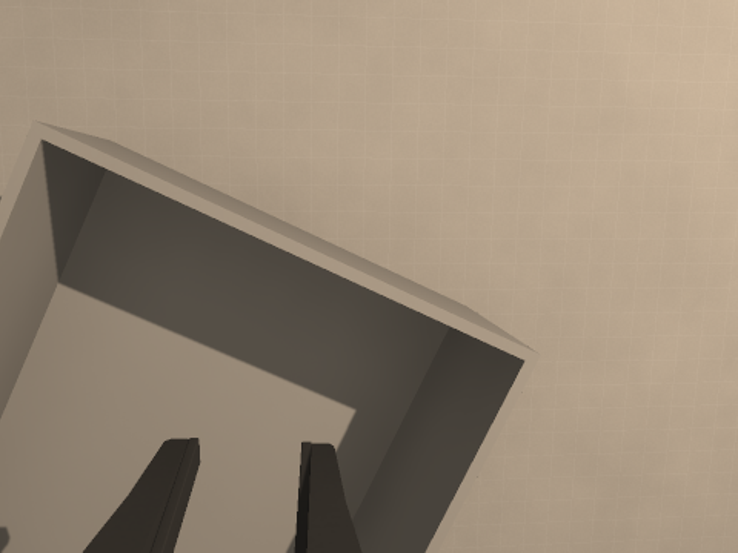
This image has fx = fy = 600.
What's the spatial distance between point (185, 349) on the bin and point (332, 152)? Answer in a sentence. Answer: It comes to 0.091m.
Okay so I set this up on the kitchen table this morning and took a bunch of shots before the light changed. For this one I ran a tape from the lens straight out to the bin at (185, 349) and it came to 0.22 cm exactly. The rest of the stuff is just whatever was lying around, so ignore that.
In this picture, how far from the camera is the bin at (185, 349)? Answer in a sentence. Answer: That 0.22 cm doesn't fit this picture. I'd estimate 0.22m.
